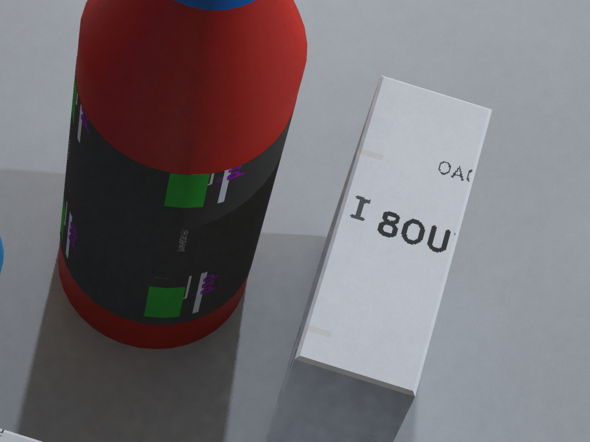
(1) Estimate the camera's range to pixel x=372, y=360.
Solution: 46.6 cm.
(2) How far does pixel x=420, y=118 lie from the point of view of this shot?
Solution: 49.7 cm.
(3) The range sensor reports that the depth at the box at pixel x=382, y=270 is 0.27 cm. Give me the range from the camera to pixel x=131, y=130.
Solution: 46 cm.
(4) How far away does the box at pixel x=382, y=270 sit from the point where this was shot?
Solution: 0.27 cm can't be right. It looks like about 47.7 cm.
